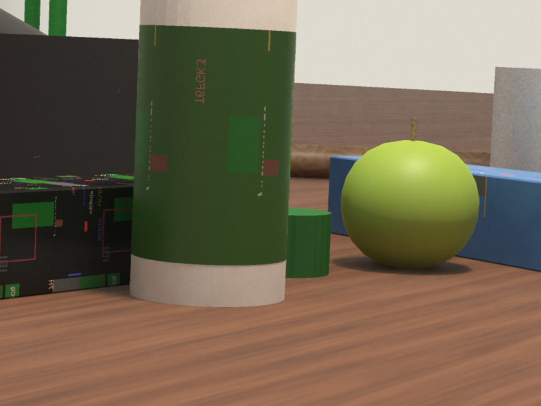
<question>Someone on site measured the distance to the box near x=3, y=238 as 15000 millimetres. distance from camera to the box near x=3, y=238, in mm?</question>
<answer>It looks closer to 602 millimetres, so I'd double-check that 15000 millimetres.</answer>
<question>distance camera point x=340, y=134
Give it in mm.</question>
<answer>2056 millimetres</answer>
